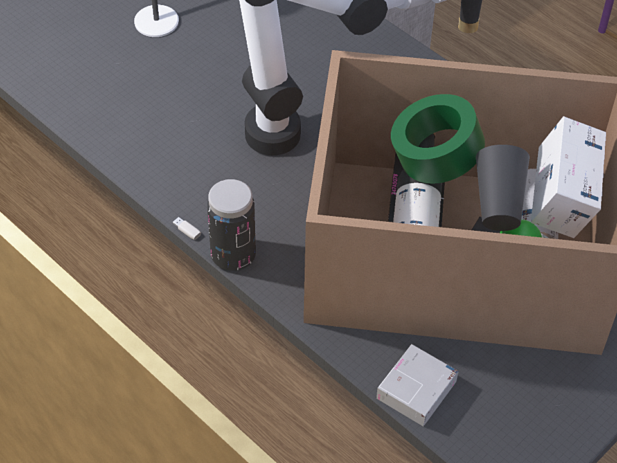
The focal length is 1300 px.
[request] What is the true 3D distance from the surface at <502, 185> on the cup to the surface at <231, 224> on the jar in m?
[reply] 0.36 m
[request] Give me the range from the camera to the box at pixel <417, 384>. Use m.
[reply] 1.67 m
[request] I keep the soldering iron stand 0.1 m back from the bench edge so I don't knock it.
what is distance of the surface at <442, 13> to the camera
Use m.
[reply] 3.34 m
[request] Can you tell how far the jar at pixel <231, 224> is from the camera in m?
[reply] 1.72 m
